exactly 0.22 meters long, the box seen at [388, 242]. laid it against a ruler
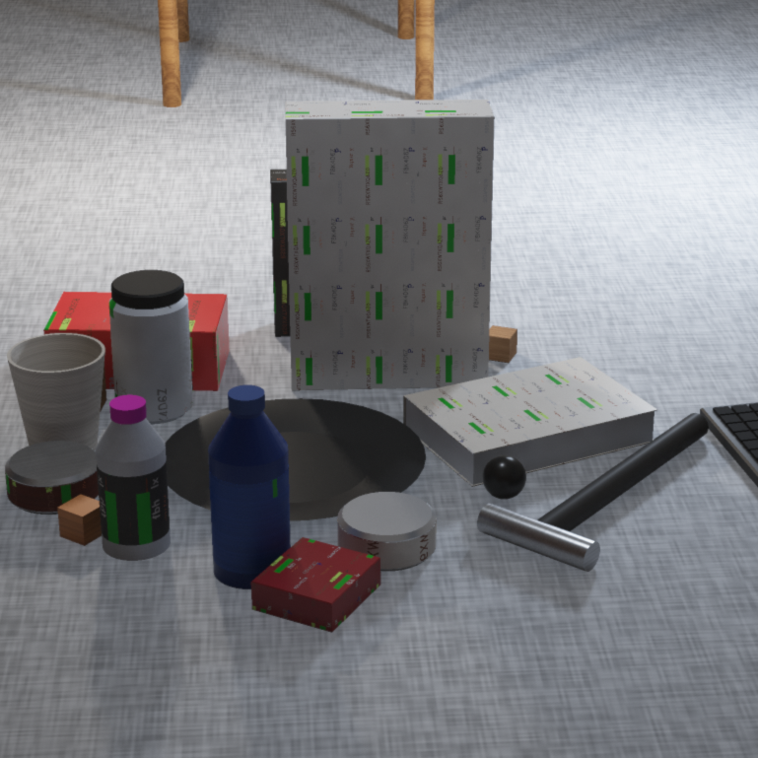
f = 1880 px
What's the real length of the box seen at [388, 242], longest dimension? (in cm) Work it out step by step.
Actual size = 22.0 cm (from the question)
Answer: 22.0 cm
